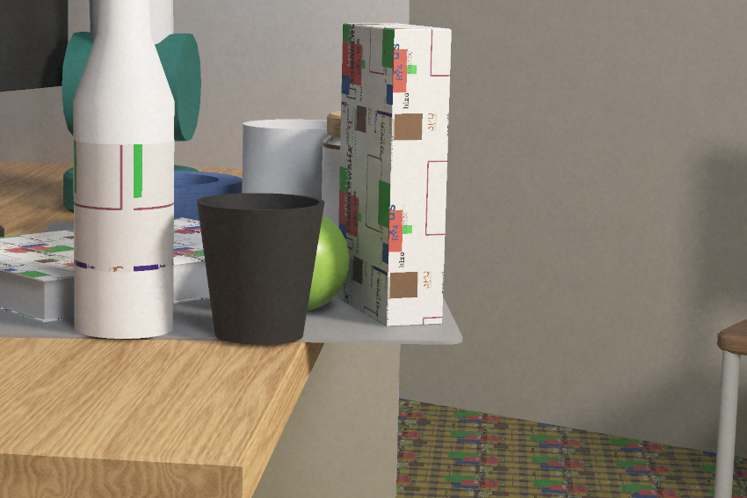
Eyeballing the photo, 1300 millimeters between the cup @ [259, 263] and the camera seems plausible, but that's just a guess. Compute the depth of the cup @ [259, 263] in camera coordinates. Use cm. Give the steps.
Real span ≈ 6.3 cm
Endpoints: (206, 268), (313, 268)
Span in the image = 313 - 206 = 107 px
Focal length ≈ 1760 px
Depth = focal length * real span / span in the image = 1760 * 6.3 / 107 = 103.6 cm
